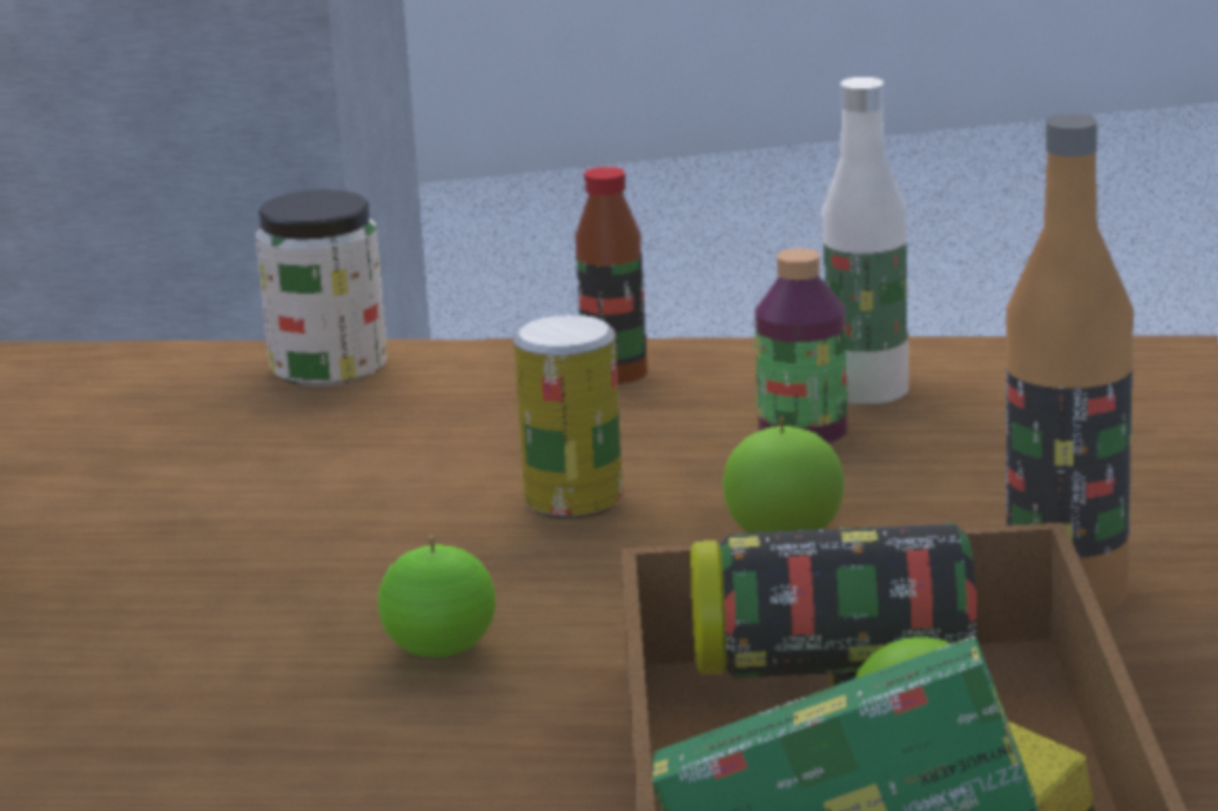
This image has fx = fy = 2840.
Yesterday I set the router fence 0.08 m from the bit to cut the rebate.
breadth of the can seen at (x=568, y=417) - 0.06 m.
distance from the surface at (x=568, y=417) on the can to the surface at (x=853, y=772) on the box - 0.58 m.
